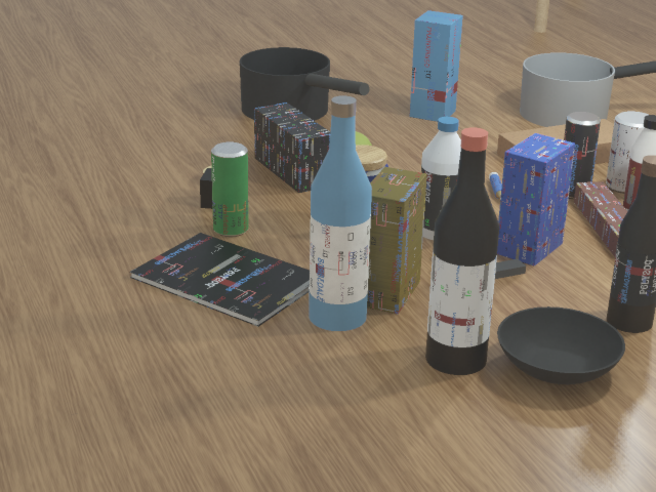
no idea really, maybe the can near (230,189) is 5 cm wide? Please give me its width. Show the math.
Depth ≈ 171.2 cm
Endpoints: (212, 189), (247, 189)
Size in the image = 247 − 212 = 35 px
Focal length ≈ 1170 px
Actual size = depth × size in the image / focal length = 171.2 × 35 / 1170 = 5.1 cm
